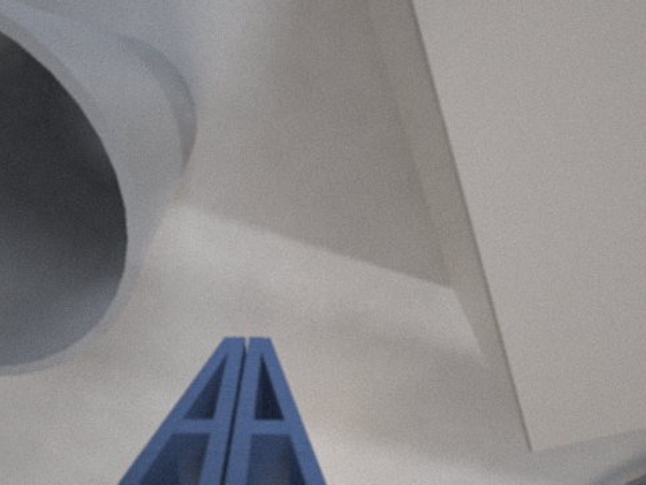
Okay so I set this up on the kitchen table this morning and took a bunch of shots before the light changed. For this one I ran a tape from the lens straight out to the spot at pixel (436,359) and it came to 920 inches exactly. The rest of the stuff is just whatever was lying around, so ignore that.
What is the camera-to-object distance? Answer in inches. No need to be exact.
920 inches can't be right. It looks like about 9 inches.

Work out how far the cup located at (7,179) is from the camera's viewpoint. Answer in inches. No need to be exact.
About 6 inches

